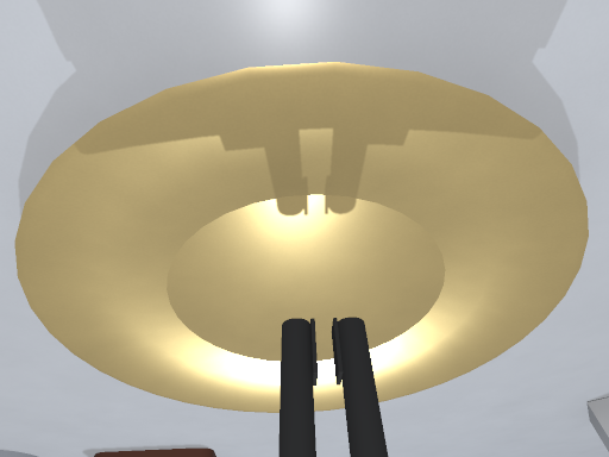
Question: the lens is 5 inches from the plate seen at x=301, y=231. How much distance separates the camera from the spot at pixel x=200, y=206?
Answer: Roughly 4 inches

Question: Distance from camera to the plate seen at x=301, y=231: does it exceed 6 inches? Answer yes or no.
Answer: No

